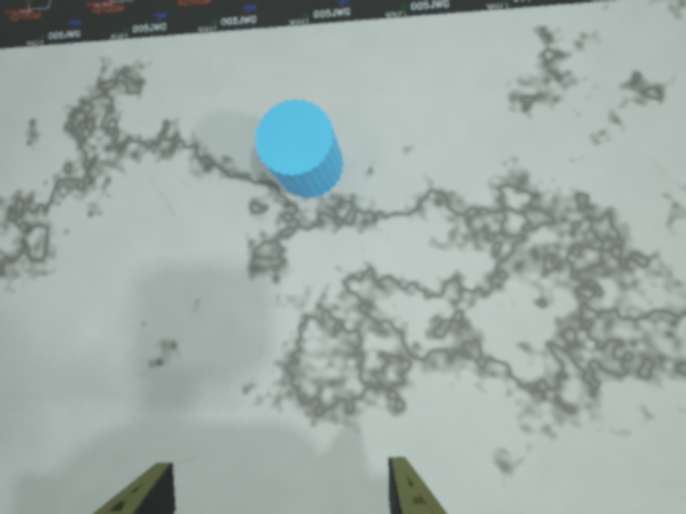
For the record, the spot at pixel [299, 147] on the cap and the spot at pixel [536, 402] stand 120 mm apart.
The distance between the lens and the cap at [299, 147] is 158 mm.
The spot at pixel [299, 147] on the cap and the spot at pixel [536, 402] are 120 mm apart.
